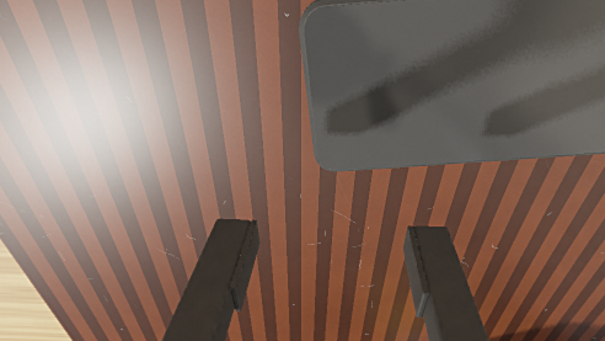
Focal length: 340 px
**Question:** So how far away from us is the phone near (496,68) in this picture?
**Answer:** About 0.126 metres.

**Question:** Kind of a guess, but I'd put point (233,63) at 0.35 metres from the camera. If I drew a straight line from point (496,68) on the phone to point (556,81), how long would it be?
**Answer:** About 0.026 metres.

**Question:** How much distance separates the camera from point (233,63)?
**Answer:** About 0.142 metres.

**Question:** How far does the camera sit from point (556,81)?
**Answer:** About 0.127 metres.

